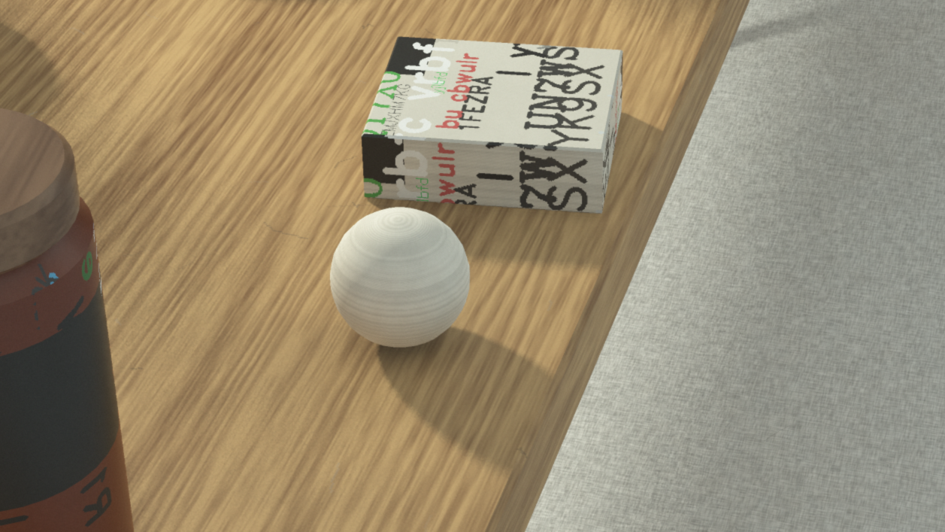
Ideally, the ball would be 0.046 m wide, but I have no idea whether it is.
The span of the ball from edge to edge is 0.042 m.
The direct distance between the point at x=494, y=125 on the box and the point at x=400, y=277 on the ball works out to 0.104 m.
